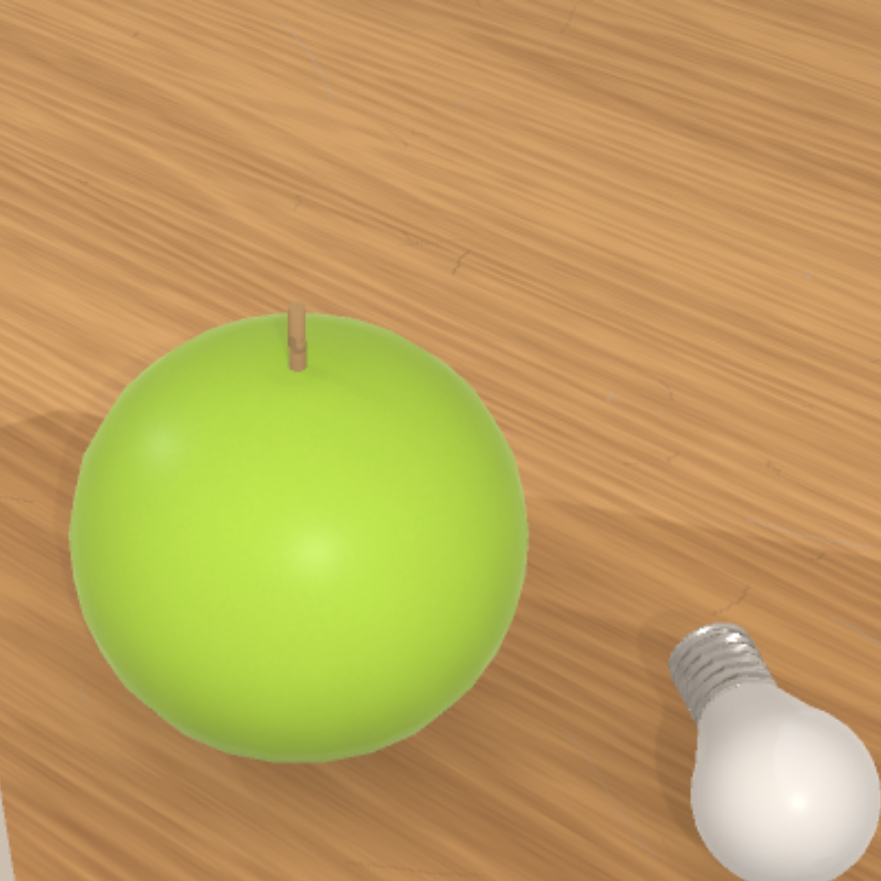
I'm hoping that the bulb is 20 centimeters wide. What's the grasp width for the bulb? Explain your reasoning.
Depth ≈ 28.5 cm
Edge pixels: (695, 824), (811, 709)
Span in the image = sqrt((811 - 695)^2 + (824 - 709)^2) = 163 px
Focal length ≈ 2000 px
Actual span = depth * span in the image / focal length = 28.5 * 163 / 2000 = 2.3 cm
